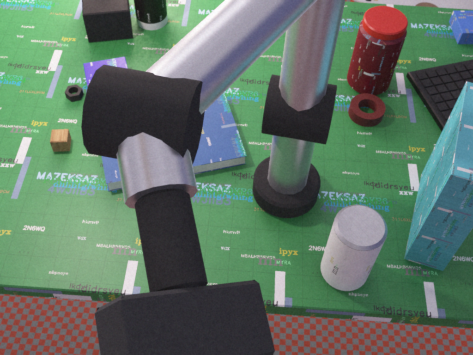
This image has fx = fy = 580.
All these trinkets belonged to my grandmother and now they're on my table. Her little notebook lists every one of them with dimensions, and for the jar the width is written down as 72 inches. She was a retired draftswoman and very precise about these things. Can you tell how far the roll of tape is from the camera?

about 37.8 inches

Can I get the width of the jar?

It looks closer to 2.9 inches, so I'd double-check that 72 inches.

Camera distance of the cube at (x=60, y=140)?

about 35.6 inches

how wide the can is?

about 2.5 inches

